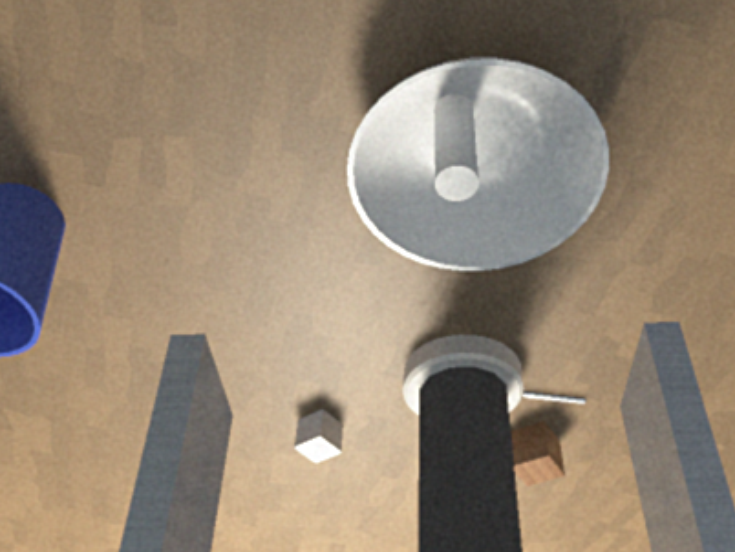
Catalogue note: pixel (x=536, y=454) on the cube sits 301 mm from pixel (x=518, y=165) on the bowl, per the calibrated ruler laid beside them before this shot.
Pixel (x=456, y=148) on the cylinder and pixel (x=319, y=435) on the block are 348 mm apart.
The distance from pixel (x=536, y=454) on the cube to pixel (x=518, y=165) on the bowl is 301 mm.
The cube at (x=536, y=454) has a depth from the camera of 716 mm.
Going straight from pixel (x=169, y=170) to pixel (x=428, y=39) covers 197 mm.
